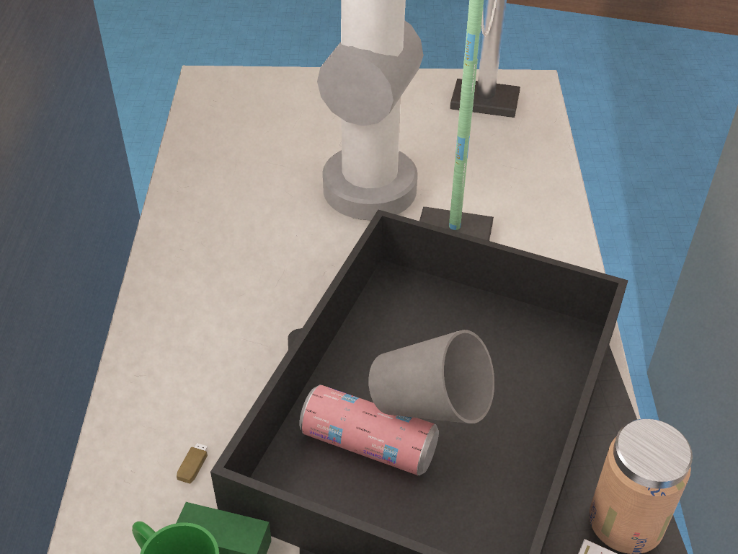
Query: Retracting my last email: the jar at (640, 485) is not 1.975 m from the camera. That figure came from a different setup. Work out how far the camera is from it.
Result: 0.811 m
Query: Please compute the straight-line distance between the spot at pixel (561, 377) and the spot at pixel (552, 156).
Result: 0.405 m
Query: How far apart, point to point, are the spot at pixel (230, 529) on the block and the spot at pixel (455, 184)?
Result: 0.498 m
